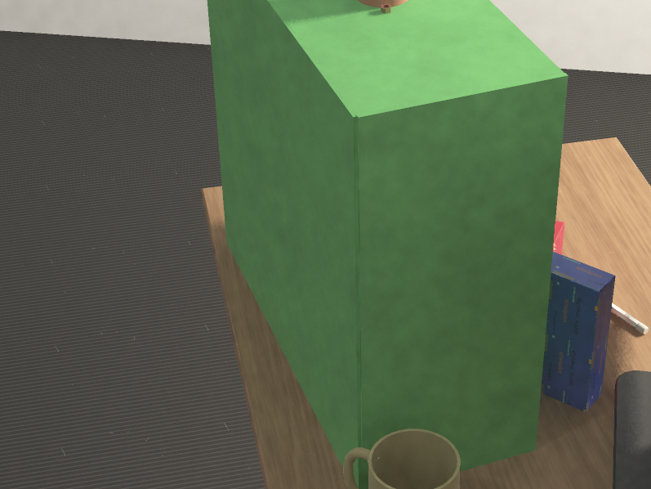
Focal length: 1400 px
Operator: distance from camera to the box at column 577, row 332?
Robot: It's about 149 cm away.
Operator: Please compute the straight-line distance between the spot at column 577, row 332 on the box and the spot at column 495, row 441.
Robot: Straight line: 15 cm.
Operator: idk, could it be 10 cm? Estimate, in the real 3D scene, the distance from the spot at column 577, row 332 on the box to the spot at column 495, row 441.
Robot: Estimated: 15 cm.
